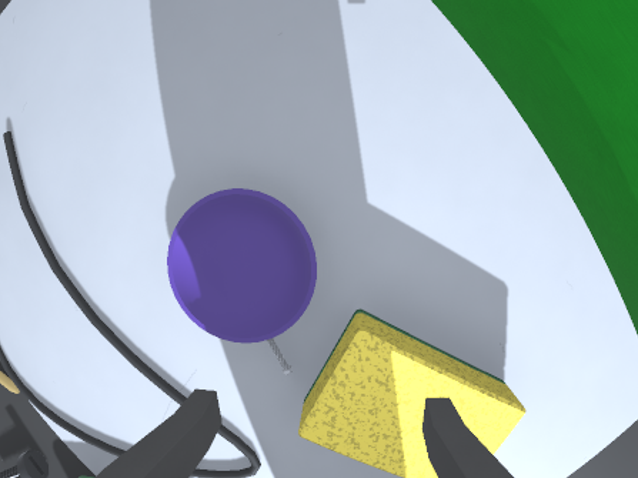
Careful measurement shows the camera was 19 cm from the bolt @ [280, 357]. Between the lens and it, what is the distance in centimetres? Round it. 19 cm.
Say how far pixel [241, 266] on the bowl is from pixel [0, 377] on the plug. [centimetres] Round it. 21 cm.
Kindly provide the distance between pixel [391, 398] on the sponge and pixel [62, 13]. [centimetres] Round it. 28 cm.
